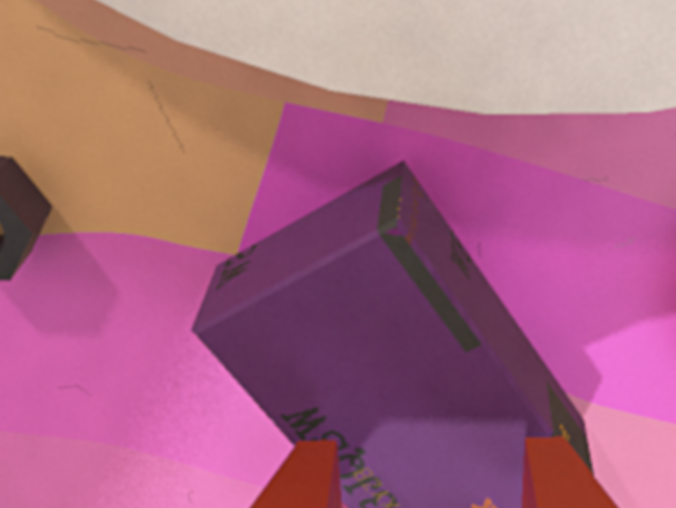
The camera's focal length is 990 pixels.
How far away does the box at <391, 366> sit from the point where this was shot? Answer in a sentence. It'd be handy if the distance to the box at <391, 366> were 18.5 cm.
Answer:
The depth of the box at <391, 366> is 16.3 cm.
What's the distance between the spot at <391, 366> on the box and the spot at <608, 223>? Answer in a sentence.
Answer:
In the real scene, the spot at <391, 366> on the box and the spot at <608, 223> are separated by 4.6 cm, point to point.
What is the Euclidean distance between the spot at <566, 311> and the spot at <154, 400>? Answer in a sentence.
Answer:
A straight line from the spot at <566, 311> to the spot at <154, 400> would be 8.3 cm long.
